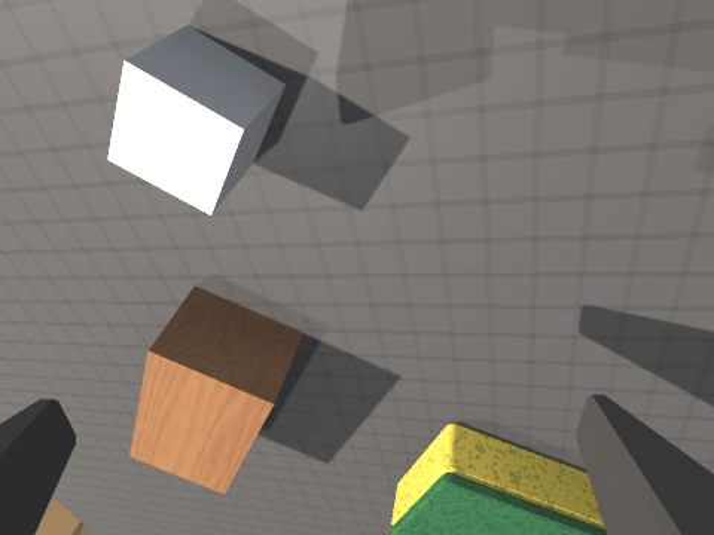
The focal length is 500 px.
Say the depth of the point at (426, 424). 0.239 m
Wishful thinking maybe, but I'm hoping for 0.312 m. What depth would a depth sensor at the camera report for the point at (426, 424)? 0.239 m
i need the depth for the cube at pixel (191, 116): 0.124 m
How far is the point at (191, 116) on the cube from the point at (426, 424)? 0.177 m
